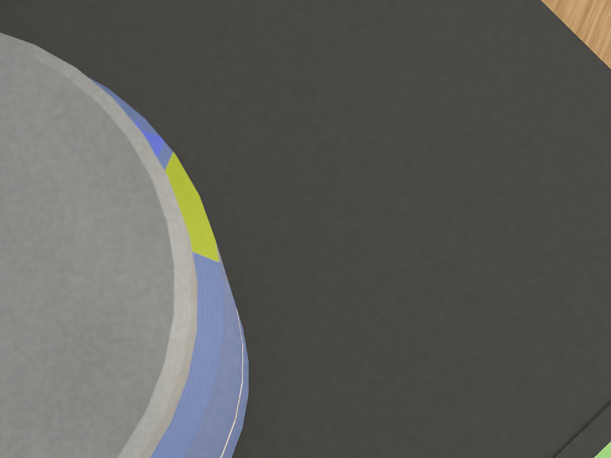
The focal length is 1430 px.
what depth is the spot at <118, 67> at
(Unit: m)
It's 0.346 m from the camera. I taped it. 0.346 metres
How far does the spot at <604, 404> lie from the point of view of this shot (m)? Around 0.331 metres
